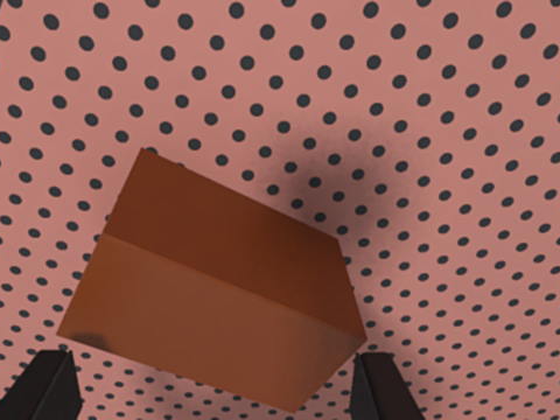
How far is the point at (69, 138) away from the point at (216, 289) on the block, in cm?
8 centimeters.
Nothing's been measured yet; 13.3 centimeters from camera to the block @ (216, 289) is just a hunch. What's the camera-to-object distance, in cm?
12.8 centimeters.
